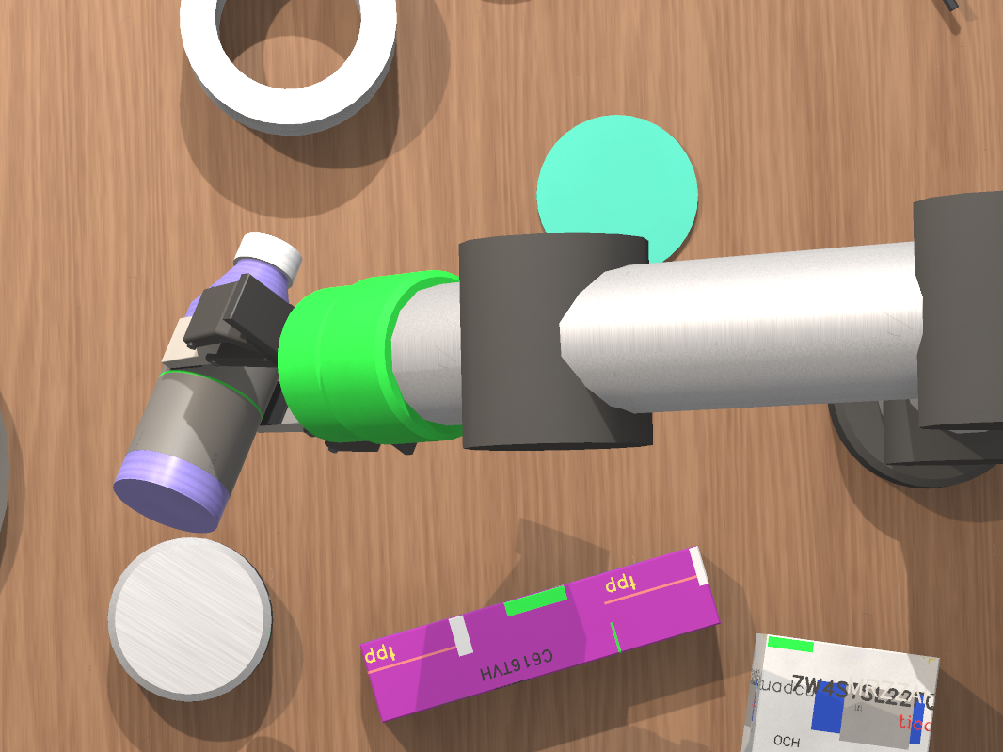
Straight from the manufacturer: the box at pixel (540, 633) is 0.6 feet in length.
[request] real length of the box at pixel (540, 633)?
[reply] 0.6 feet
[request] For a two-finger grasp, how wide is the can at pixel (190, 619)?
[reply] 0.3 feet
